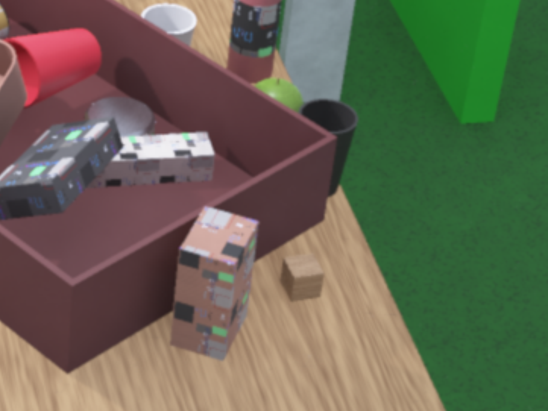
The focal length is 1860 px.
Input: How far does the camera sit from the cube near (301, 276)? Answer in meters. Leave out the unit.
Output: 2.03
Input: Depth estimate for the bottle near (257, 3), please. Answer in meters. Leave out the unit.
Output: 2.3
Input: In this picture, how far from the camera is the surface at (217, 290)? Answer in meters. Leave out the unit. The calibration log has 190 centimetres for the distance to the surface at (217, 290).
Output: 1.9
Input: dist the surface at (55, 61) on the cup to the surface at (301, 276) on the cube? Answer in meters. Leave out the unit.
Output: 0.4
